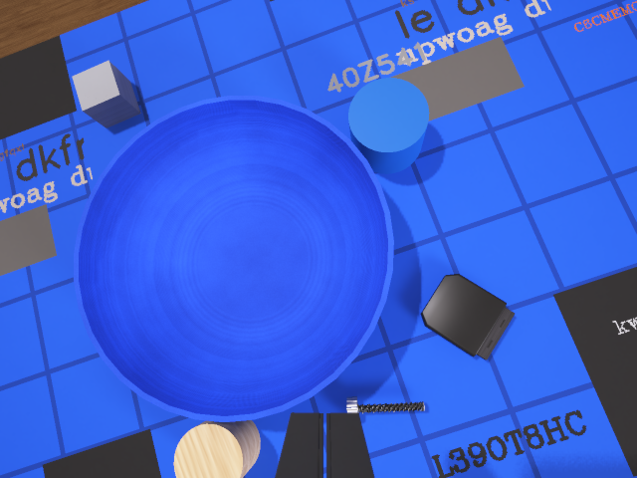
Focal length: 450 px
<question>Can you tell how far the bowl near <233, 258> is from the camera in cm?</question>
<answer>30.4 centimeters</answer>
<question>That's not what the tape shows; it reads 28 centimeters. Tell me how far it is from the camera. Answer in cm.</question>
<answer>28 centimeters</answer>
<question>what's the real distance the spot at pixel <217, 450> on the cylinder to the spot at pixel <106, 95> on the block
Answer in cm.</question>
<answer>22.2 centimeters</answer>
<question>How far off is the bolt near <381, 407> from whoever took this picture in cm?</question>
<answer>24.9 centimeters</answer>
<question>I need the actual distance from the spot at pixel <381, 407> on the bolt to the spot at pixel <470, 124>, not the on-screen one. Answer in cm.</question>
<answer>17.7 centimeters</answer>
